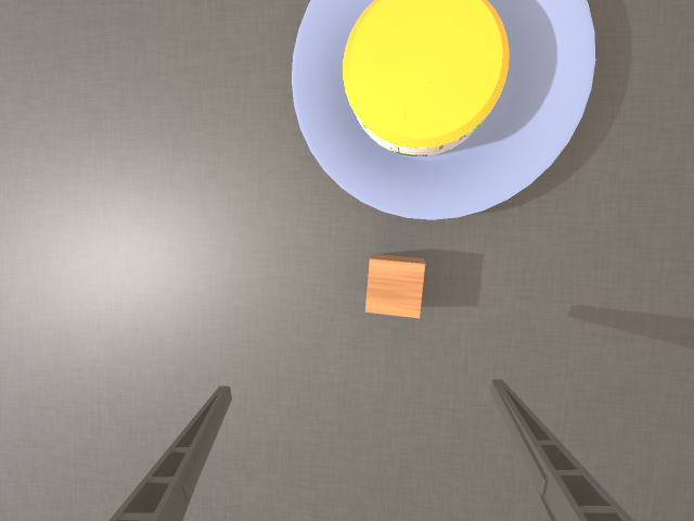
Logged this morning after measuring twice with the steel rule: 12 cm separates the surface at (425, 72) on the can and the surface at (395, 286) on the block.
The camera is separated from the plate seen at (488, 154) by 23.9 cm.
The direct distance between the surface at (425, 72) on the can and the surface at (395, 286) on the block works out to 12 cm.
